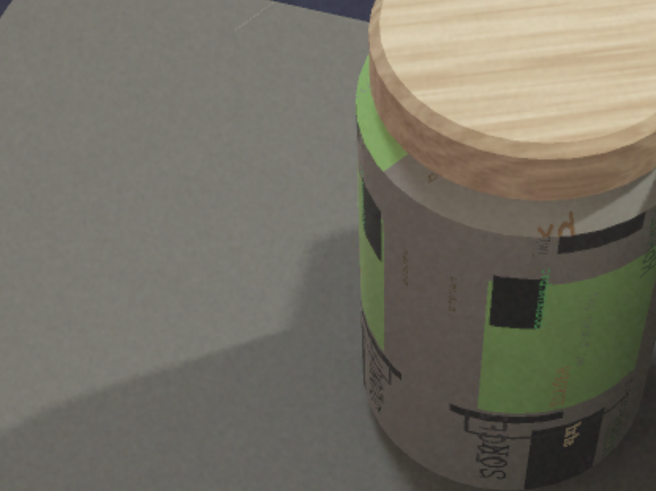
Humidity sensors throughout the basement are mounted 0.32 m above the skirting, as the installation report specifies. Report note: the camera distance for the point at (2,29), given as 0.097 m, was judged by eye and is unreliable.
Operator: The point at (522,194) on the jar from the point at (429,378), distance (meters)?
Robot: 0.065
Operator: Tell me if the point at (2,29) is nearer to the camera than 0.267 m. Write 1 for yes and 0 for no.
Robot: 0
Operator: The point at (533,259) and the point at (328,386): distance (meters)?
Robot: 0.106
